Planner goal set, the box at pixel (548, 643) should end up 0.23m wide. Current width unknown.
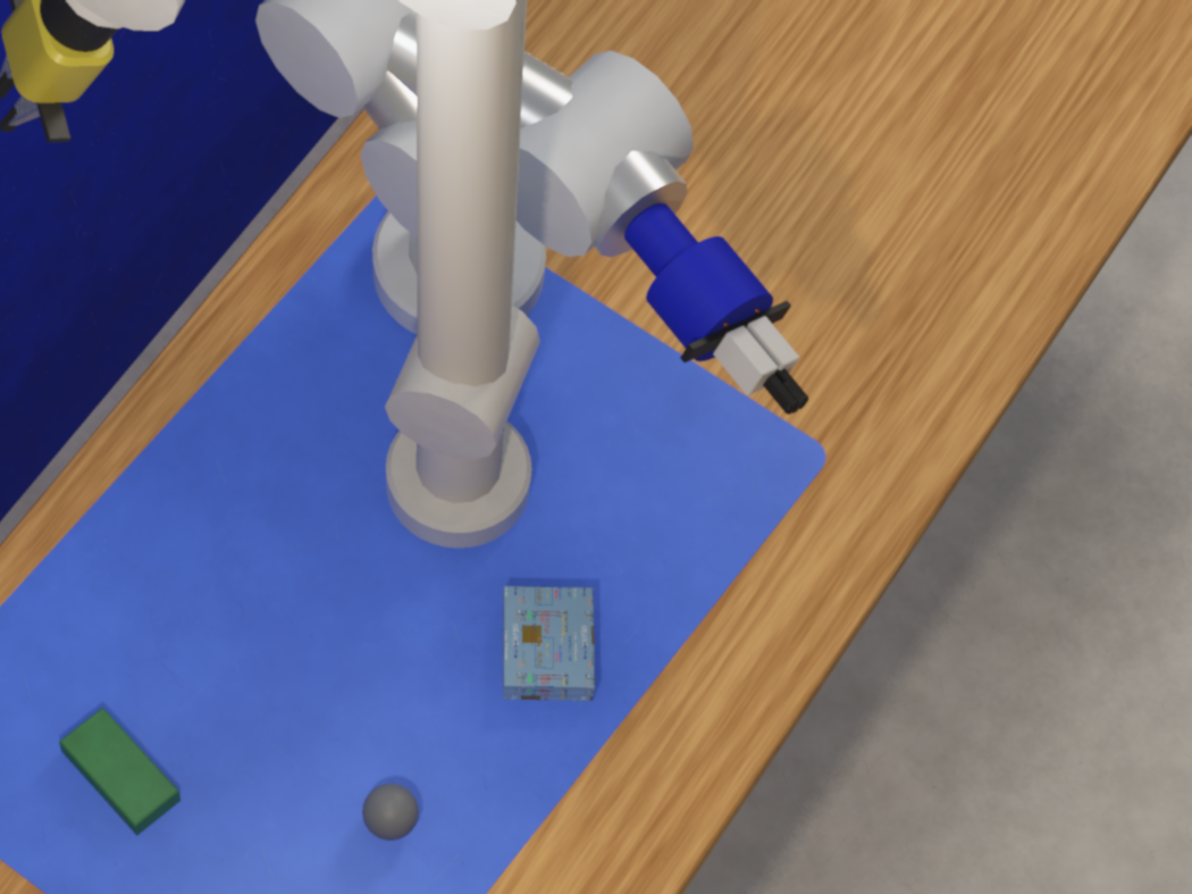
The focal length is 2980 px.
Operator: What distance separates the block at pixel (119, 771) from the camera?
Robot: 2.27m
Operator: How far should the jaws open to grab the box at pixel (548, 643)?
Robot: 0.07m
